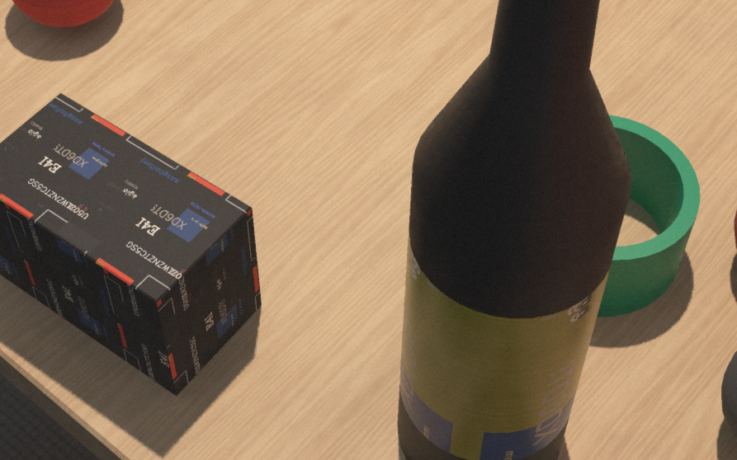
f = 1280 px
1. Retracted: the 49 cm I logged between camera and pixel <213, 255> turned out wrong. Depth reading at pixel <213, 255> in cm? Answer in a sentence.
It's 56 cm away.
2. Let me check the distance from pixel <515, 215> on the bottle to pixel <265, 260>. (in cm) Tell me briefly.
Roughly 25.6 cm in a straight line.
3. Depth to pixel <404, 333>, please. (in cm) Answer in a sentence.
It's about 51.8 cm away.
